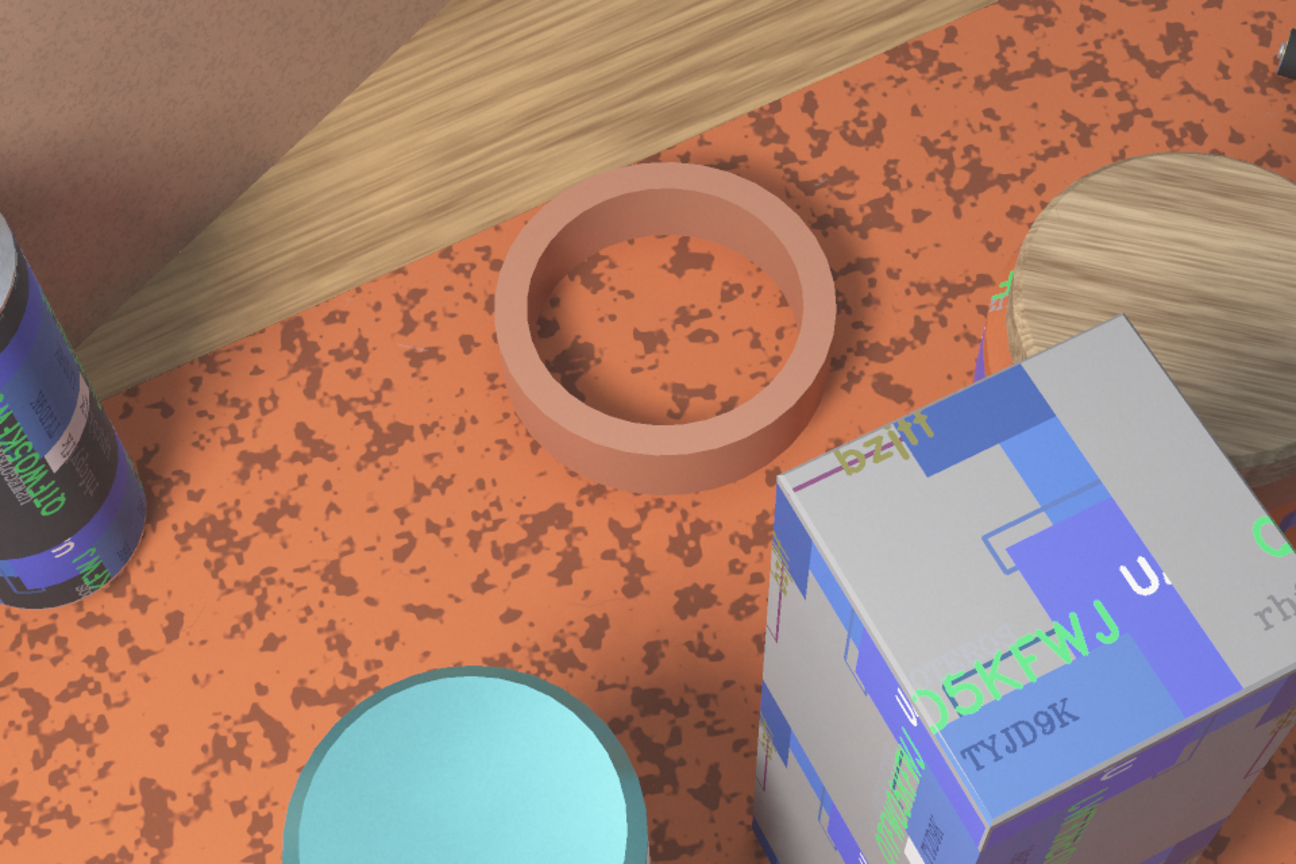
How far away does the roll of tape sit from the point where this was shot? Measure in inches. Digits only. 24.1
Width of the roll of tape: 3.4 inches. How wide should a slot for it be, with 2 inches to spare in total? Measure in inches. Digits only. 5.4
